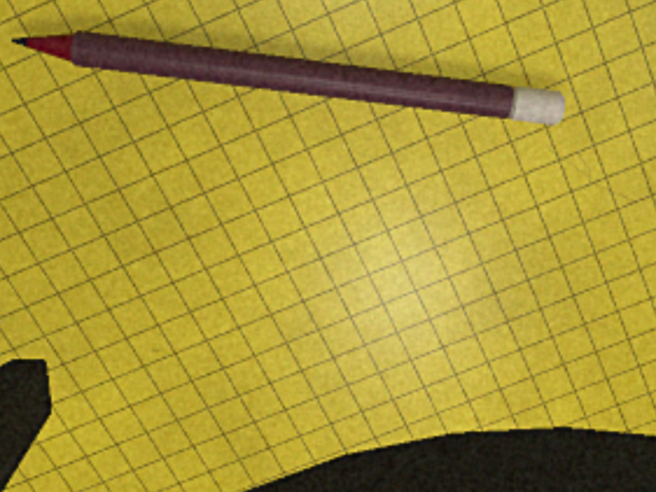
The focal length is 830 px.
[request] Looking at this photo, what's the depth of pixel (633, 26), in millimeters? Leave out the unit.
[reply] 195
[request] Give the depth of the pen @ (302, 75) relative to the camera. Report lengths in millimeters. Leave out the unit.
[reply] 196
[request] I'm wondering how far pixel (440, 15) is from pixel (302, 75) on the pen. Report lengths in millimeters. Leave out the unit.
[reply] 37
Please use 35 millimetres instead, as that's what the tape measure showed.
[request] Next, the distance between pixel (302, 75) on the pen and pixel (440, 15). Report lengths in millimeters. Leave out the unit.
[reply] 35
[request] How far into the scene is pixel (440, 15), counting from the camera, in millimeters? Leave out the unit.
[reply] 186
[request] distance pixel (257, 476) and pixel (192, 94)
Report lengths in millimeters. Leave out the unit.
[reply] 110
